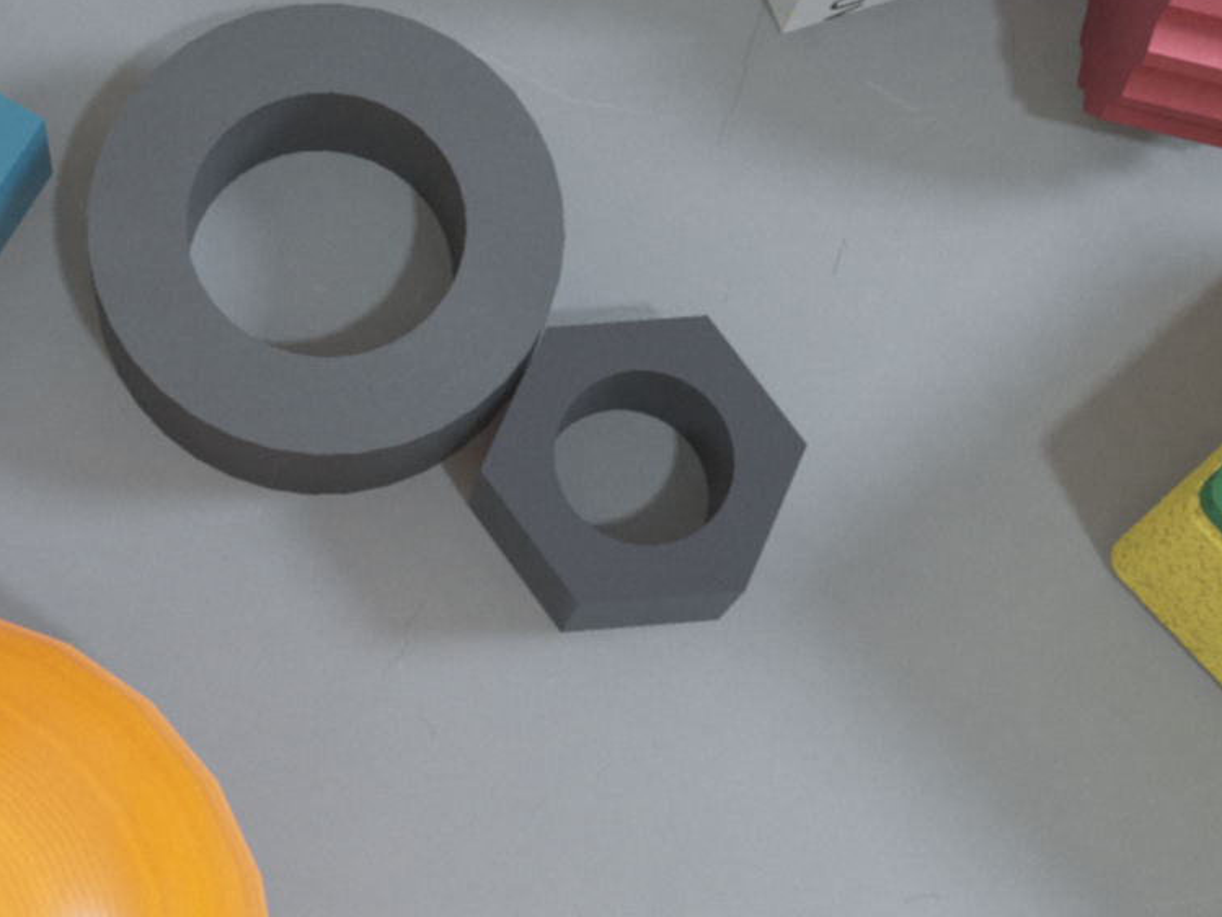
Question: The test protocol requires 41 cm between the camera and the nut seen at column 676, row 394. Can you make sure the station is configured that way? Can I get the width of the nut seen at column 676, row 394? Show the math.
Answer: Distance ≈ 30.4 cm
Edges: (504, 418), (770, 532)
Span in the image = √((770 − 504)² + (532 − 418)²) = 289 px
Focal length ≈ 2720 px
Real span = distance × span in the image / focal length = 30.4 × 289 / 2720 = 3.2 cm
